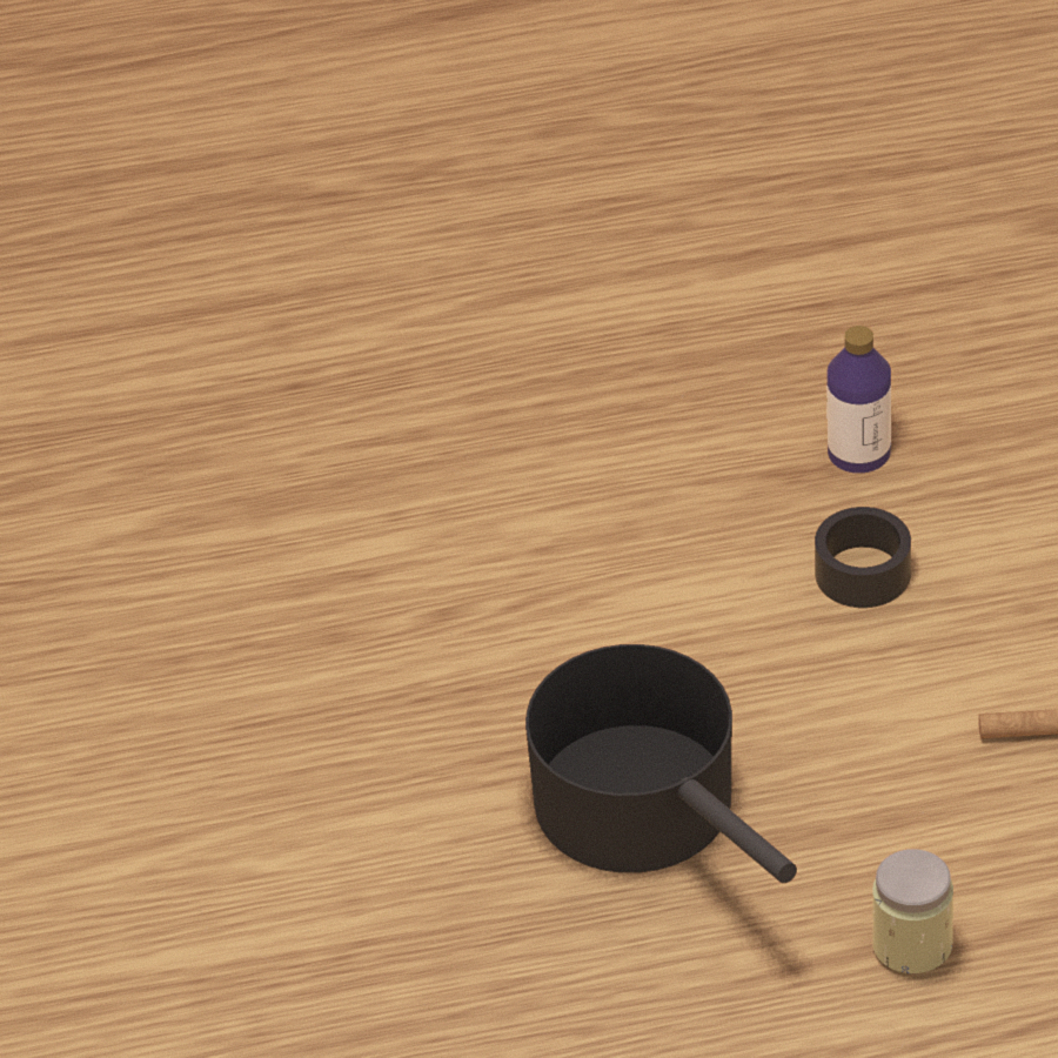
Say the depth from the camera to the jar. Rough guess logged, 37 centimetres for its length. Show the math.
Real size ~ 11.9 cm
Opposite edges: (912, 849), (912, 972)
Size in pixels = 972 - 849 = 123 px
Focal length ~ 4970 px
Depth = focal length * real size / size in pixels = 4970 * 11.9 / 123 = 480.8 cm
